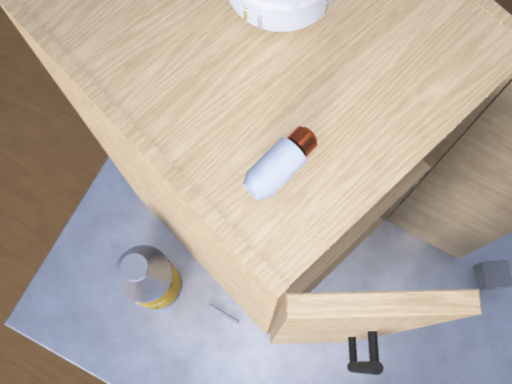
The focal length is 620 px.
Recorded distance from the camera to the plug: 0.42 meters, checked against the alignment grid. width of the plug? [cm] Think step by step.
Distance ≈ 42.0 cm (as stated)
Edge pixels: (268, 150), (293, 175)
Apparent span = √((293 - 268)² + (175 - 150)²) = 35 px
Actual span = distance · apparent span / focal length = 42.0 · 35 / 620 = 2.4 cm
